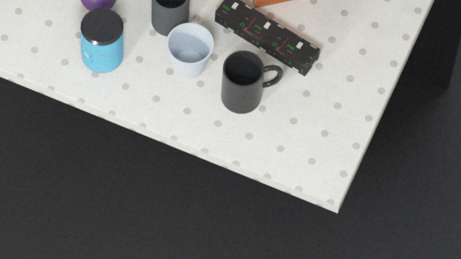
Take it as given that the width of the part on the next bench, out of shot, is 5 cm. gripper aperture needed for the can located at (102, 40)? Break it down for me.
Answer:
Depth ~ 441.3 cm
Endpoints: (81, 40), (123, 40)
Size in the image = 123 - 81 = 42 px
Focal length ~ 2580 px
Physical size = depth * size in the image / focal length = 441.3 * 42 / 2580 = 7.2 cm
